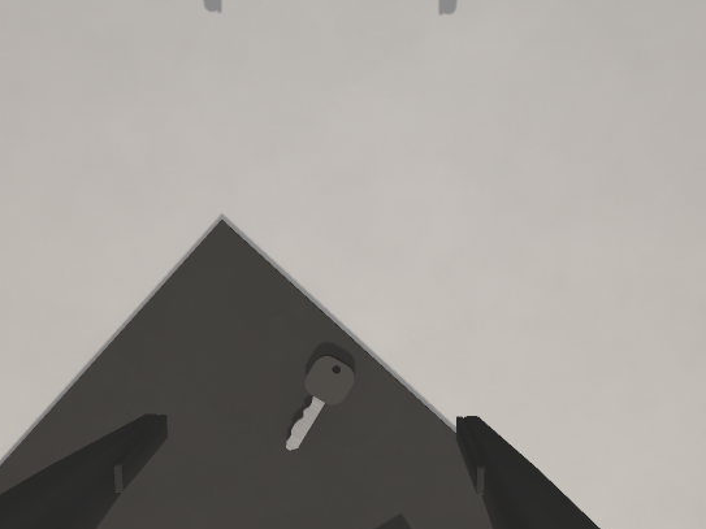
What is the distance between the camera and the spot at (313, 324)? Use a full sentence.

The camera is separated from the spot at (313, 324) by 208 mm.

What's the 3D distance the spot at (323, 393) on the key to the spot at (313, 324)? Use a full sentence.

In the real scene, the spot at (323, 393) on the key and the spot at (313, 324) are separated by 33 mm, point to point.

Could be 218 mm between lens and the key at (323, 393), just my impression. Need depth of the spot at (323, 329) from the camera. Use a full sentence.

The distance from the camera to the spot at (323, 329) is 208 mm.

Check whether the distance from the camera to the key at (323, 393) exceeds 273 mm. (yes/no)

No.

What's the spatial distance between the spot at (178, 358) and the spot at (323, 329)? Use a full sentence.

Between the spot at (178, 358) and the spot at (323, 329), the distance is 72 mm.

